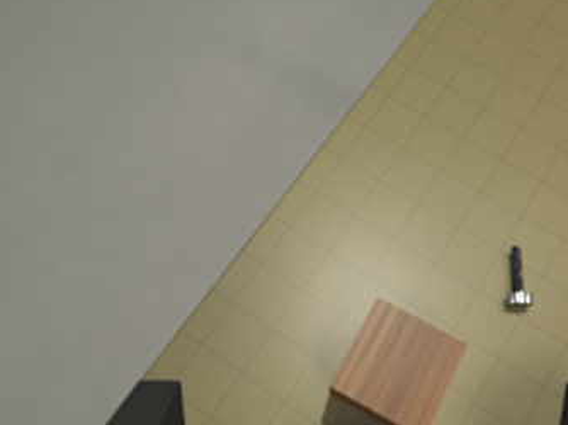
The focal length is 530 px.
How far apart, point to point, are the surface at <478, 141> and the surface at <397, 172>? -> approximately 61 millimeters
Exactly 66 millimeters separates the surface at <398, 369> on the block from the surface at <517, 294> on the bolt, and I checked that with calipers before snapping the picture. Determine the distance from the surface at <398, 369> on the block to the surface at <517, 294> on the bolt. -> 66 millimeters
